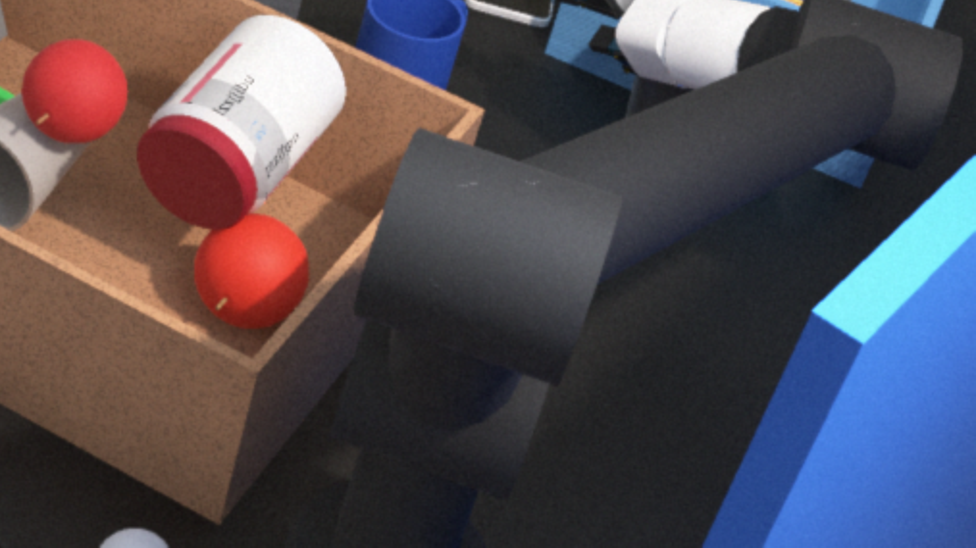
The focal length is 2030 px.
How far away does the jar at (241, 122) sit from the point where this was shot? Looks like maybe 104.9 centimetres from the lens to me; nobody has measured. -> Roughly 119.7 centimetres
